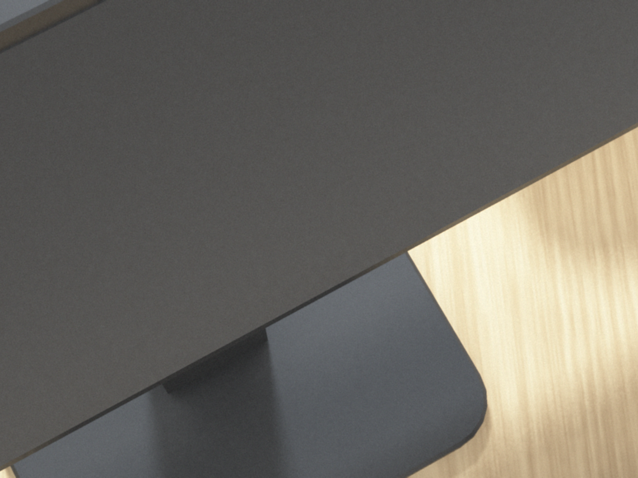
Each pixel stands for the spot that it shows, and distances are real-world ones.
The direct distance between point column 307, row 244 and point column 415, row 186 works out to 0.048 m.
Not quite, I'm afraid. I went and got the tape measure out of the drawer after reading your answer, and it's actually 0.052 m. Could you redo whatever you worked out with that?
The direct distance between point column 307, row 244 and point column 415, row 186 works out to 0.052 m.
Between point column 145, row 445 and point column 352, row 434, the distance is 0.108 m.
